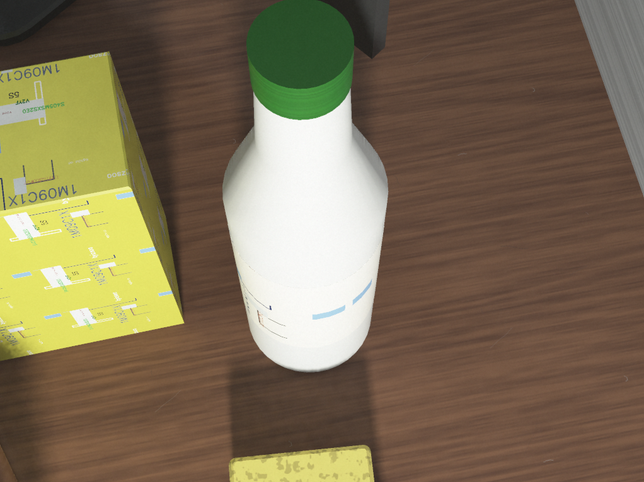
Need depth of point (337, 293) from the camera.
About 39.2cm
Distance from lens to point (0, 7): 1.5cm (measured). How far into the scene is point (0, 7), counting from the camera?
It looks closer to 55.5cm, so I'd double-check that 1.5cm.
